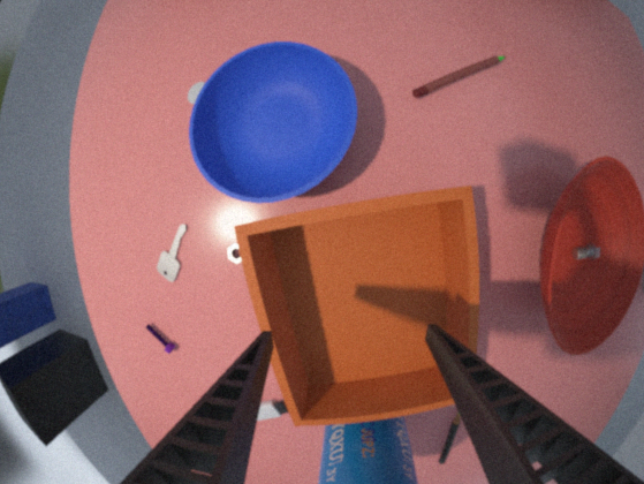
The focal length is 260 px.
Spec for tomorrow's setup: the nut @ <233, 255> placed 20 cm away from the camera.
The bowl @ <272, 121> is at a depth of 16 cm.
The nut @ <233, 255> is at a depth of 18 cm.
